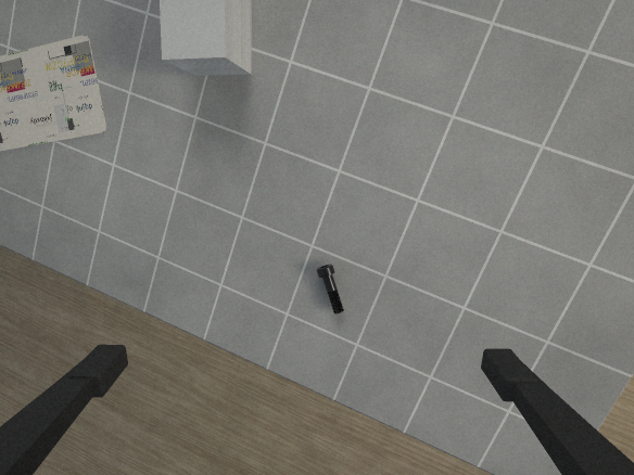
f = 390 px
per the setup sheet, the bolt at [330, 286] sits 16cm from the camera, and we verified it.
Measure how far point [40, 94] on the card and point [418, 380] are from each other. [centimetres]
21.3

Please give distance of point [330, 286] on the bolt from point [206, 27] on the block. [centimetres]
10.5

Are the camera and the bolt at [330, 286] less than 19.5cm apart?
Yes

